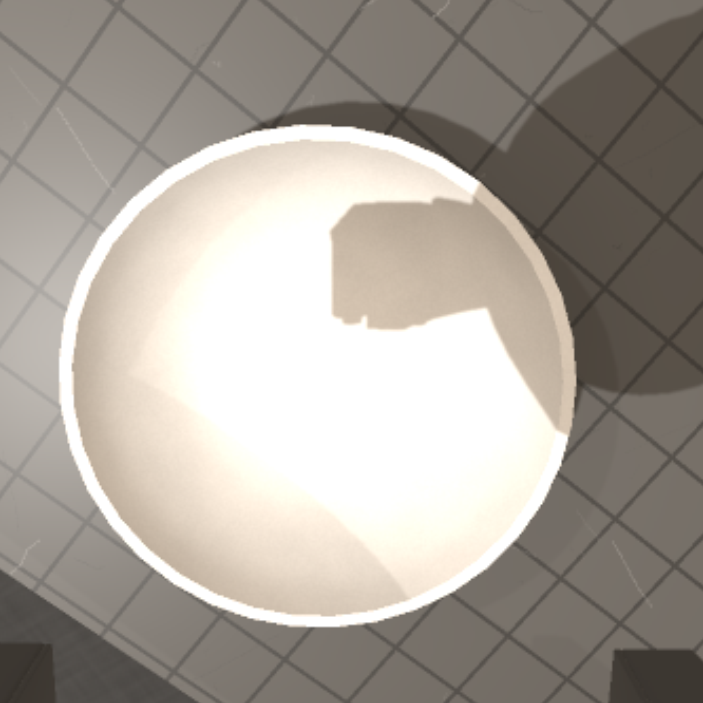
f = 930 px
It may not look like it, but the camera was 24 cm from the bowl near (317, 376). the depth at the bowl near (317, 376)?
The depth is 24 cm.

